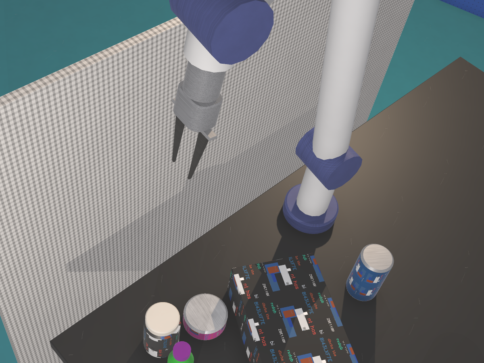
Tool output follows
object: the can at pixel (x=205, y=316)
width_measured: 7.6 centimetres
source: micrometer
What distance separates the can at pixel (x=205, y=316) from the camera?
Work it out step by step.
Actual span = 7.6 cm (your figure)
Edge pixels: (183, 311), (226, 321)
Span in the image = √((226 - 183)² + (321 - 311)²) = 44 px
Focal length ≈ 640 px
Depth = focal length · actual span / span in the image = 640 · 7.6 / 44 = 110.5 cm
